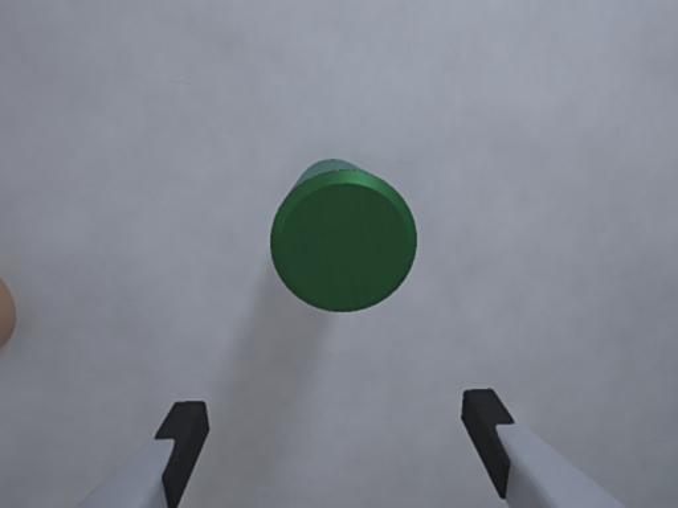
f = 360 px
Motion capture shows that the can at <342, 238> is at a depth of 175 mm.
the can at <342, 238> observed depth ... 175 mm
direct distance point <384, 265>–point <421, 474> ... 400 mm
